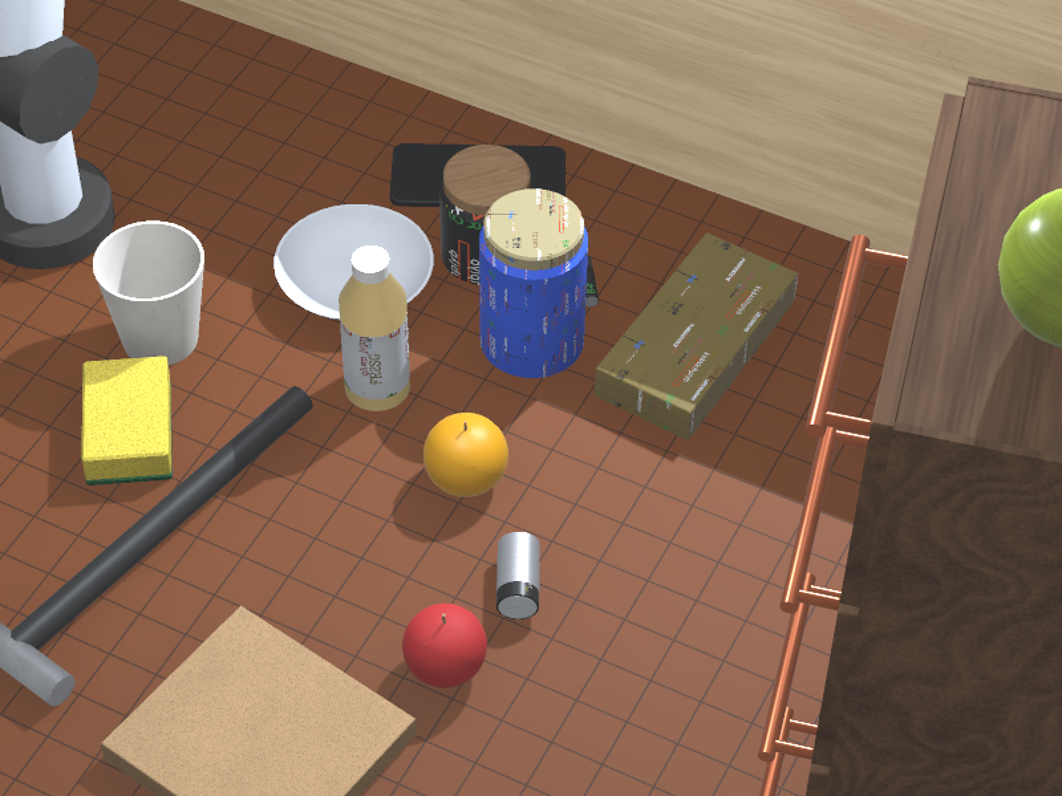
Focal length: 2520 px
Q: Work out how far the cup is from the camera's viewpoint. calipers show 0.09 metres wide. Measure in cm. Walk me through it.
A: Physical size = 9.0 cm (given)
Edges: (100, 287), (201, 295)
Size in the image = sqrt((201 - 100)^2 + (295 - 287)^2) = 101 px
Distance = focal length * physical size / size in the image = 2520 * 9.0 / 101 = 224.6 cm
